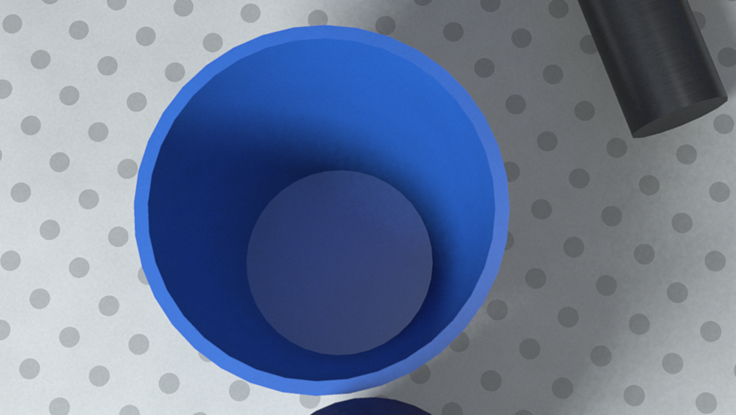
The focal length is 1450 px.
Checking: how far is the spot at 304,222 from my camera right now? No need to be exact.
0.39m.

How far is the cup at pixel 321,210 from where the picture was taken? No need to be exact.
0.39m.

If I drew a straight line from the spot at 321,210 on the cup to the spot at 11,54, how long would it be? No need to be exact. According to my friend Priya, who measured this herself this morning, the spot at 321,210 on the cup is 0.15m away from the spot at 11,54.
0.15m.

